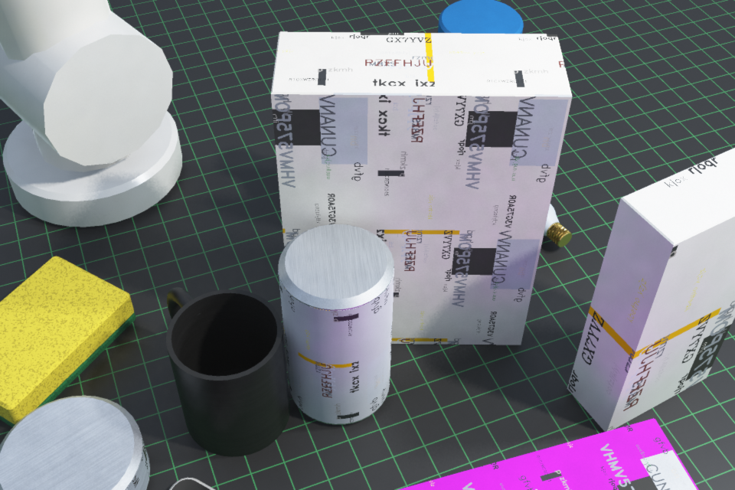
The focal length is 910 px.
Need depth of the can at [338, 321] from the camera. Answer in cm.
About 50.4 cm.
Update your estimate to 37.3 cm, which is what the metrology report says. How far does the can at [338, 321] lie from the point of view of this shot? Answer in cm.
37.3 cm.
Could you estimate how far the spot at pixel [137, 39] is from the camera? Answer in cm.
About 46.9 cm.
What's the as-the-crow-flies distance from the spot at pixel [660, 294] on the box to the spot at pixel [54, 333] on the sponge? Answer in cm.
About 28.2 cm.
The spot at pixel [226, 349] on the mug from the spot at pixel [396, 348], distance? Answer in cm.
About 8.7 cm.
